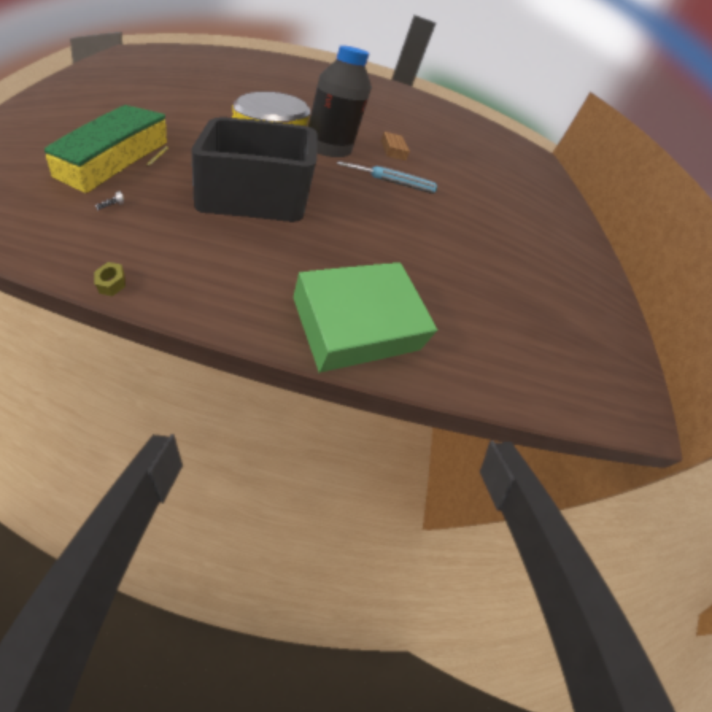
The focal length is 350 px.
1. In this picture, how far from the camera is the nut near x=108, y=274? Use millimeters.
181mm
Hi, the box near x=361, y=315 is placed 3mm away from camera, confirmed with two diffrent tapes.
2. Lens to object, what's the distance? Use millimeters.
3mm can't be right. It looks like about 194mm.
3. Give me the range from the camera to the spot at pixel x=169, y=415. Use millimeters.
803mm
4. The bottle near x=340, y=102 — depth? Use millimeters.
265mm
